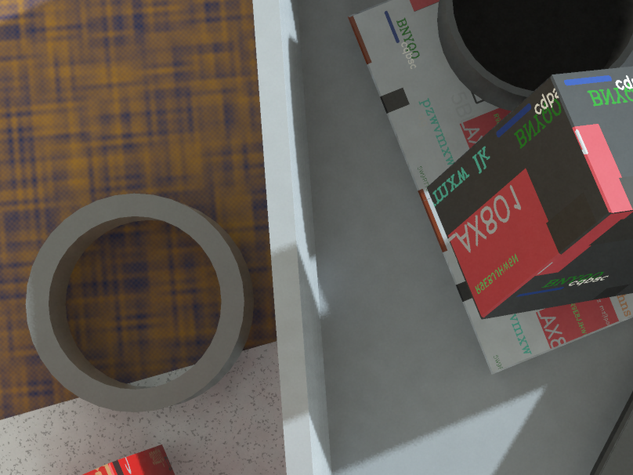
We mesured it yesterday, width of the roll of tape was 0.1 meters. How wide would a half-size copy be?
0.05 meters
